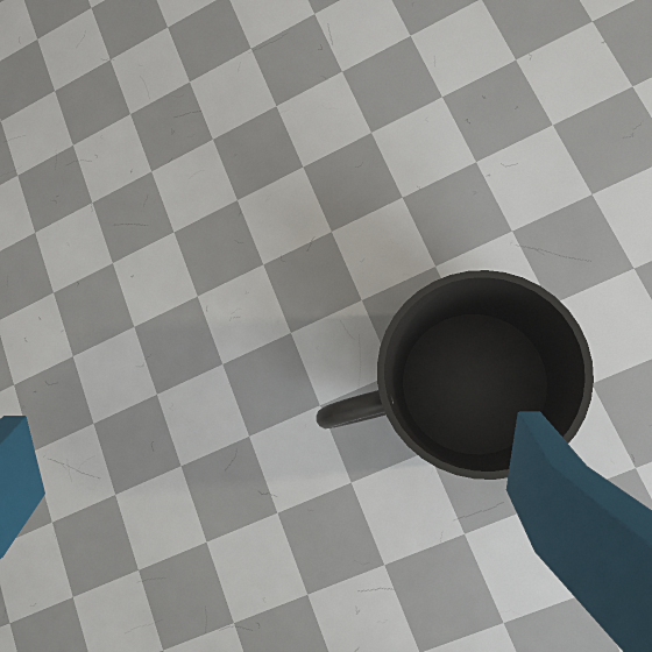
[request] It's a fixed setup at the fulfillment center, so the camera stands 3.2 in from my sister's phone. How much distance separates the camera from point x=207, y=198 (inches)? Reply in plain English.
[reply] The distance from the camera to point x=207, y=198 is 14.3 in.
